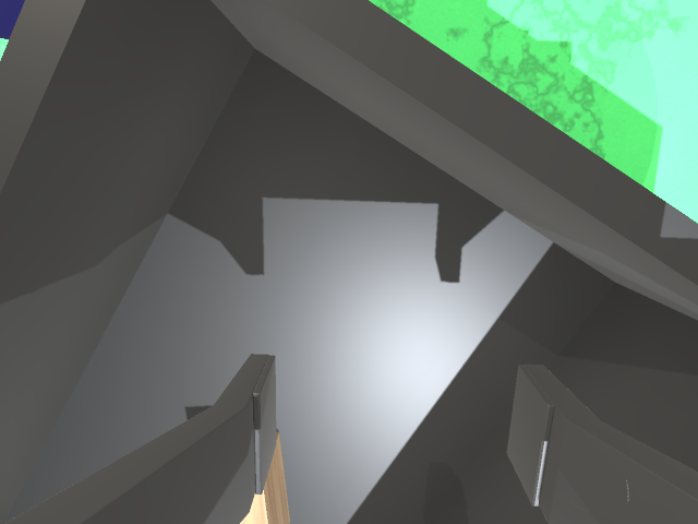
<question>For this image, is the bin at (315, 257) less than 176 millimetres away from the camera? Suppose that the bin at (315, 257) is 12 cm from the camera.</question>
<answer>yes</answer>
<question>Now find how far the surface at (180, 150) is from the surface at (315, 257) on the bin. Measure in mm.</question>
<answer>42</answer>
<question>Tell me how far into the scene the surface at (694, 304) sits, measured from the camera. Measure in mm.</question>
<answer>73</answer>
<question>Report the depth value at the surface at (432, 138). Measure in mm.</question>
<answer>74</answer>
